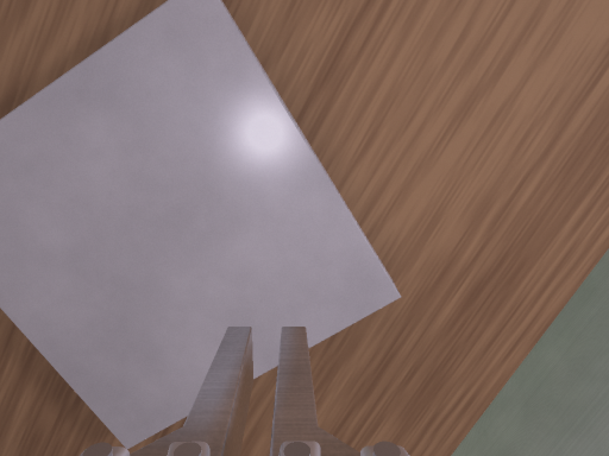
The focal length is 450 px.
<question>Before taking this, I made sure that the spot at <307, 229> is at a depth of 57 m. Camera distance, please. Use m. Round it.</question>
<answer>57 m can't be right. It looks like about 0.25 m.</answer>
